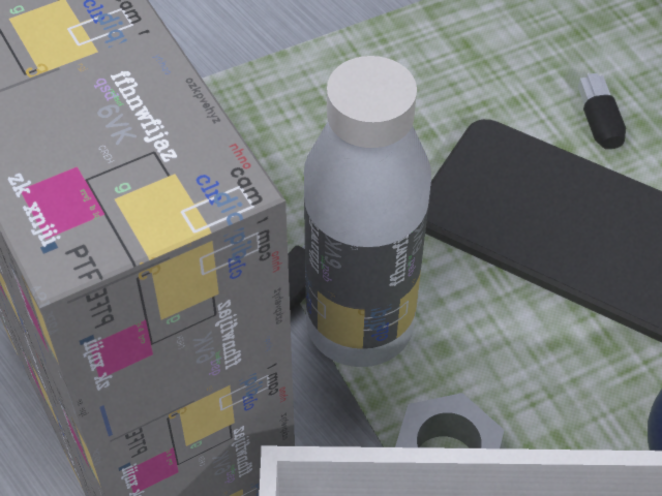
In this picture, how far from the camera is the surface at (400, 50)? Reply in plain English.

The range from the camera to the surface at (400, 50) is 0.622 metres.

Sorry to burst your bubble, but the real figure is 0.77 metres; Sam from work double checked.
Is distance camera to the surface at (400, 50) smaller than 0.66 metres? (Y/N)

N.

